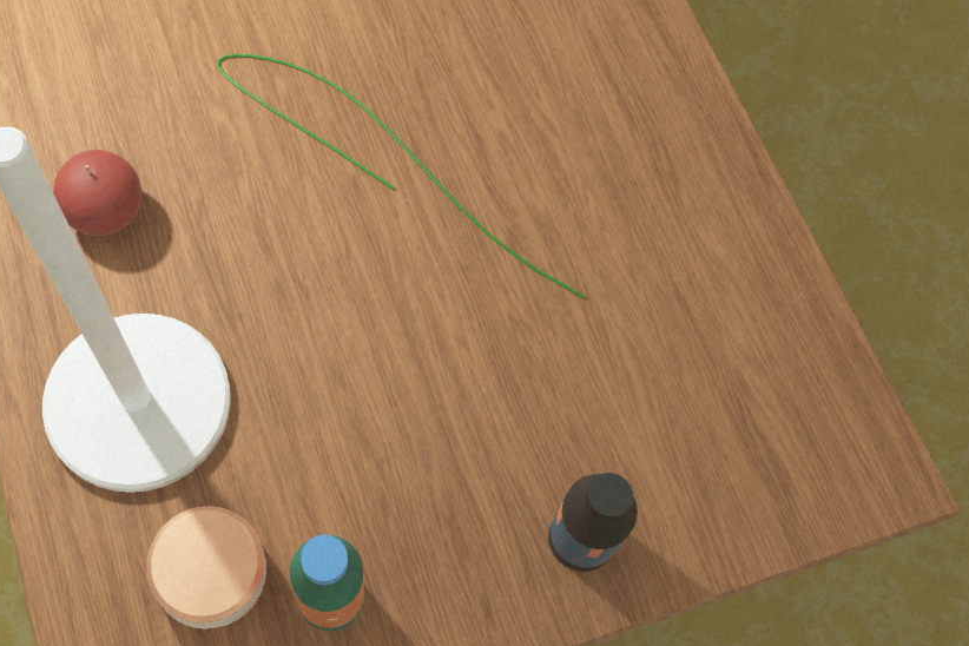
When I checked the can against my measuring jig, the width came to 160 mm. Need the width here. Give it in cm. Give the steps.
Physical span ≈ 16.0 cm (from the question)
So the width is 16.0 cm.
